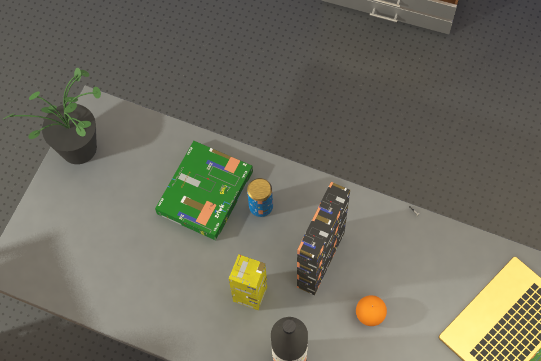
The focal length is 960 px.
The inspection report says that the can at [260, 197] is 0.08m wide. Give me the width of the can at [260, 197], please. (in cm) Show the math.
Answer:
Real span = 8.0 cm (given)
So the width is 8.0 cm.
